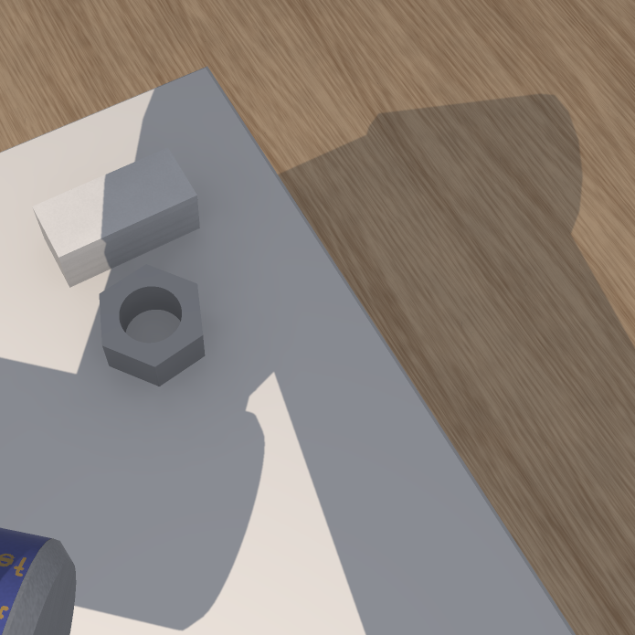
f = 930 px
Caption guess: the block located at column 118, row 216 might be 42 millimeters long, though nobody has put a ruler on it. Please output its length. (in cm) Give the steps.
Depth ≈ 37.1 cm
Opposite edges: (49, 247), (189, 183)
Size in the image = √((189 − 49)² + (247 − 183)²) = 154 px
Actual size = depth × size in the image / focal length = 37.1 × 154 / 930 = 6.1 cm
